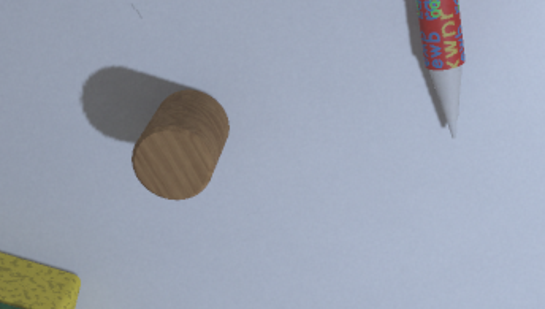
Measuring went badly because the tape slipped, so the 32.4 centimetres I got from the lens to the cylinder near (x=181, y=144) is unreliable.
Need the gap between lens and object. The camera is 31.5 centimetres from the cylinder near (x=181, y=144).
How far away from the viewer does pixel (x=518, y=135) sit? It's roughly 34.1 centimetres from the lens.
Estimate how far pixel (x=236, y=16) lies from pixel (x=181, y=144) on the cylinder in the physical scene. 5.4 centimetres
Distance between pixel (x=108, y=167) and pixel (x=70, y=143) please Around 1.7 centimetres.
